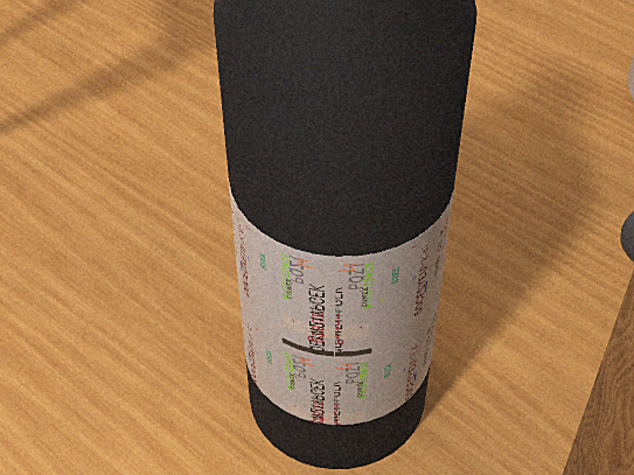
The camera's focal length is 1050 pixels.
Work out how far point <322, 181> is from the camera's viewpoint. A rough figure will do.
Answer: 35 centimetres.
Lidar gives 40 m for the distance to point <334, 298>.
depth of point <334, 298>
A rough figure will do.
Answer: That 40 m doesn't fit this picture. I'd estimate 40 centimetres.
